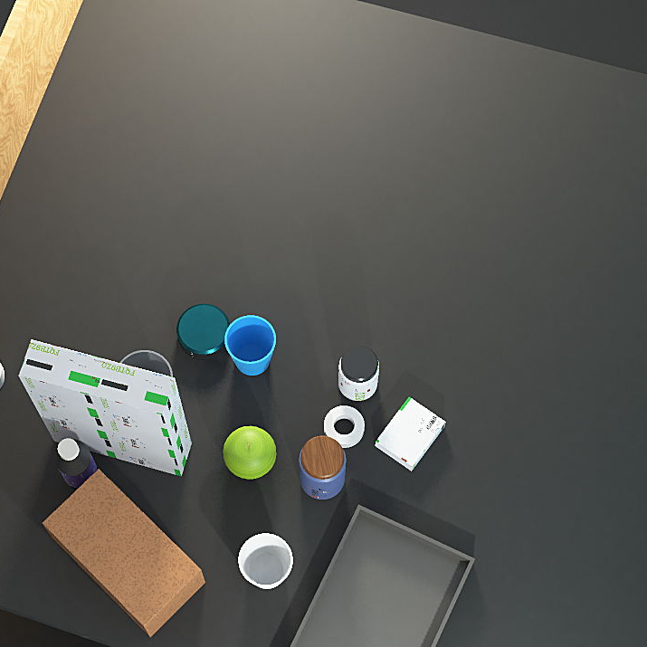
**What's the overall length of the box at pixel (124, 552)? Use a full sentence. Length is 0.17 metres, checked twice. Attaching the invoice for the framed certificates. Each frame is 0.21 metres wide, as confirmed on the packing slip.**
The longest visible dimension of the box at pixel (124, 552) is 0.17 metres.

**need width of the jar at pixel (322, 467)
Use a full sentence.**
For the jar at pixel (322, 467), the width is 0.05 metres.

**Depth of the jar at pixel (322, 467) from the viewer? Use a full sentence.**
The camera is separated from the jar at pixel (322, 467) by 1.72 metres.

